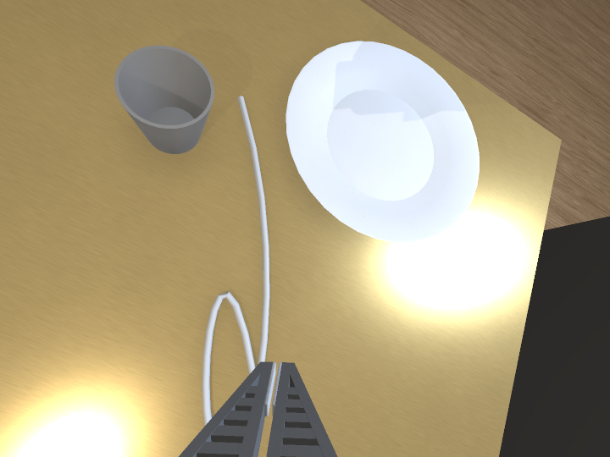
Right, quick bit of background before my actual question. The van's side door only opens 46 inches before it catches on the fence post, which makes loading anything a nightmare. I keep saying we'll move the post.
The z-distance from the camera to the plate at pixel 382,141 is 16.6 inches.
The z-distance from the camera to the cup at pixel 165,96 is 13.1 inches.
